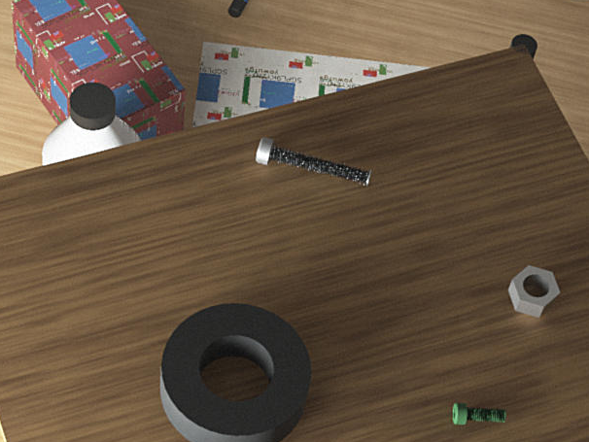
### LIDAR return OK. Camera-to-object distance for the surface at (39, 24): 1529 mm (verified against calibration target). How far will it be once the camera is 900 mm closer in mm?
629

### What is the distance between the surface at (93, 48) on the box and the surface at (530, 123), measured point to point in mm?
615

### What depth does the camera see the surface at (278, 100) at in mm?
1626

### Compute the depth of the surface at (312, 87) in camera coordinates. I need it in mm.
1638

